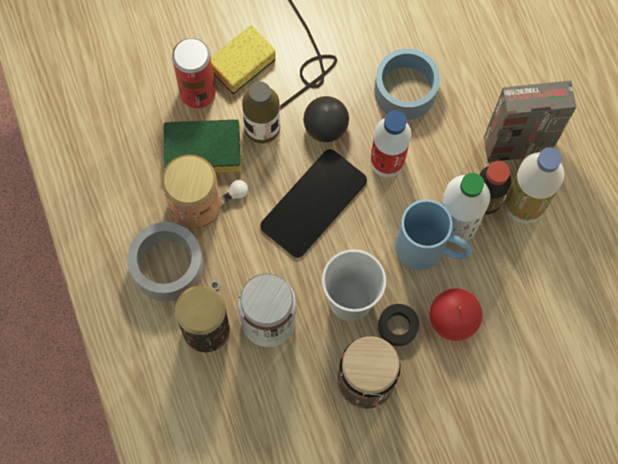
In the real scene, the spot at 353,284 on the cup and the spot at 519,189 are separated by 0.3 m, point to point.
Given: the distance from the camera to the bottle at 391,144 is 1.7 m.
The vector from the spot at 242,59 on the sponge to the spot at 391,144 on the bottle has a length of 0.3 m.
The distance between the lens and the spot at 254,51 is 1.8 m.
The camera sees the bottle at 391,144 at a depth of 1.7 m.
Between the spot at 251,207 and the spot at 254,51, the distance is 0.2 m.
